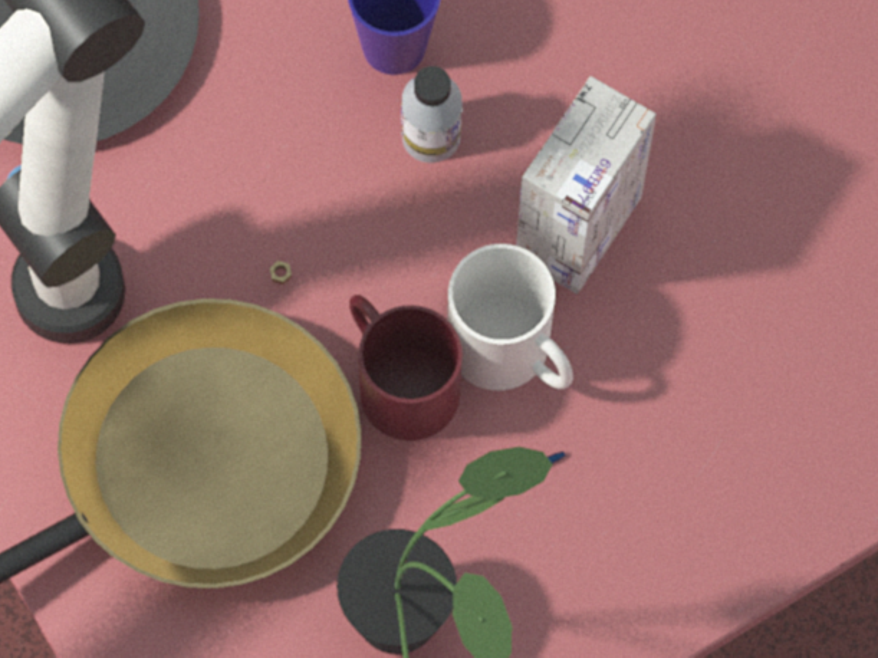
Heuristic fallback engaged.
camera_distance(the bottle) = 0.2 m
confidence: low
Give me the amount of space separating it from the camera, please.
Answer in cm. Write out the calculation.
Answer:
True size ≈ 4.6 cm
Opposite edges: (403, 114), (460, 114)
Size in pixels = 460 − 403 = 57 px
Focal length ≈ 3450 px
Distance from the camera = focal length × true size ÷ size in pixels = 3450 × 4.6 ÷ 57 = 278.4 cm
